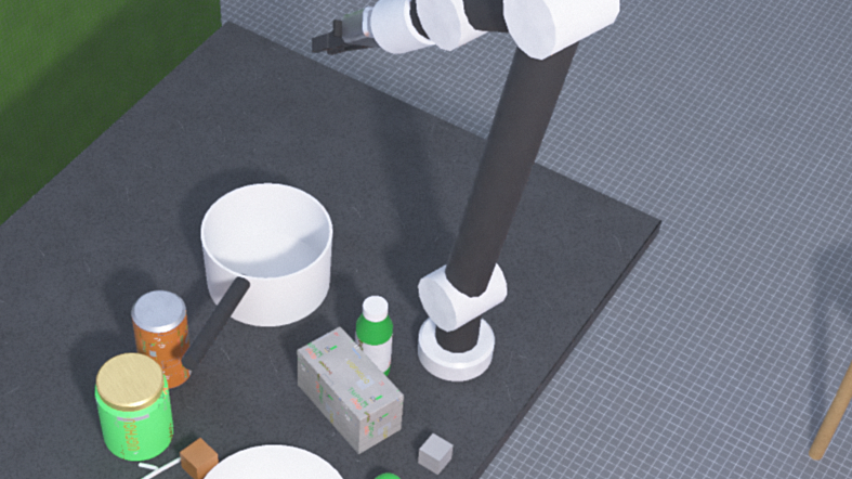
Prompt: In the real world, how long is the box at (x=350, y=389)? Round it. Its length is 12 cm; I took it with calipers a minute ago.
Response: 12 cm

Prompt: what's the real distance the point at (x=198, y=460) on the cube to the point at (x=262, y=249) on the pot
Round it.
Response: 30 cm

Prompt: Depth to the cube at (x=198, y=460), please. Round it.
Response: 143 cm

